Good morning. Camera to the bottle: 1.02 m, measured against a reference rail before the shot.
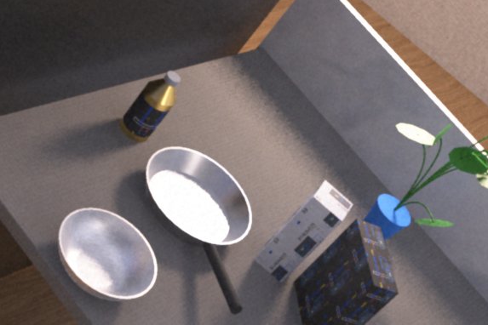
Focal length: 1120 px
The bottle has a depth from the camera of 1.02 m.
